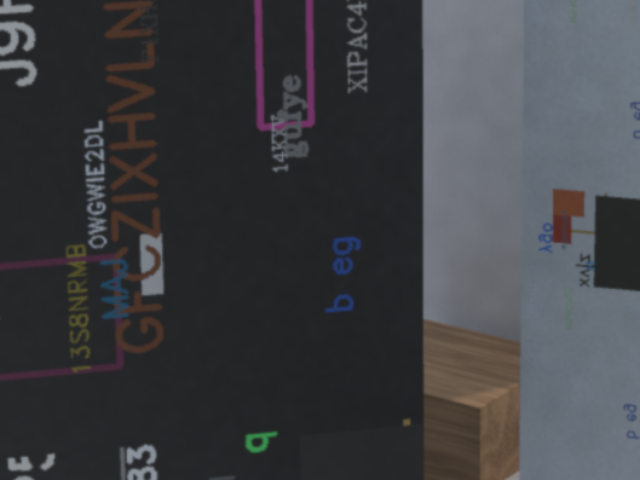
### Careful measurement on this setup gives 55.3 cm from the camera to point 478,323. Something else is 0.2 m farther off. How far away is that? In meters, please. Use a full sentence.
It works out to 0.753 m.

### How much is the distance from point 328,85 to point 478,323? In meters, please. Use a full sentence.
The segment joining point 328,85 and point 478,323 has a length of 0.133 m.

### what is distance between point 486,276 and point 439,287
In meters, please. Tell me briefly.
Straight-line distance, point 486,276 to point 439,287: 0.011 m.

